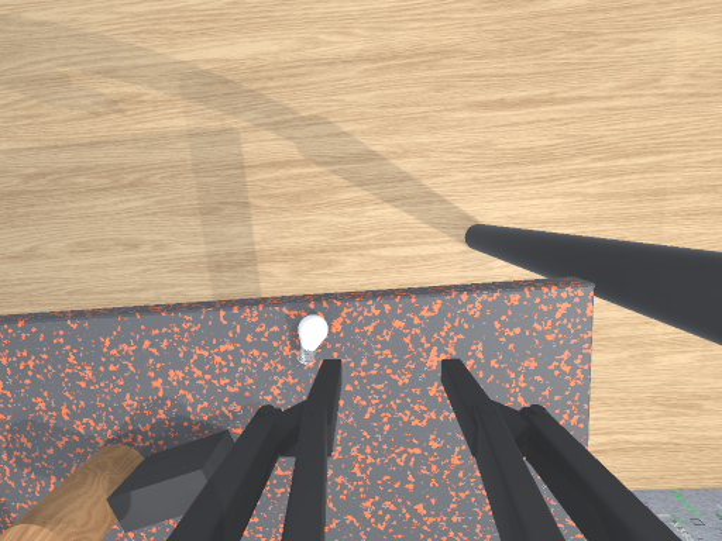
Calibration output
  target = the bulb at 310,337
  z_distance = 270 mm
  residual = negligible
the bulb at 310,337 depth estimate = 270 mm
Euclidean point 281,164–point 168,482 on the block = 1174 mm
